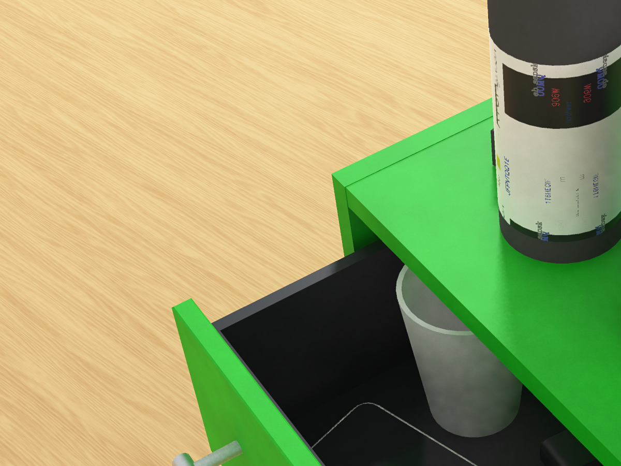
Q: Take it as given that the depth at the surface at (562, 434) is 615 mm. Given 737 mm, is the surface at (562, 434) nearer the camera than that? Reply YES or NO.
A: YES
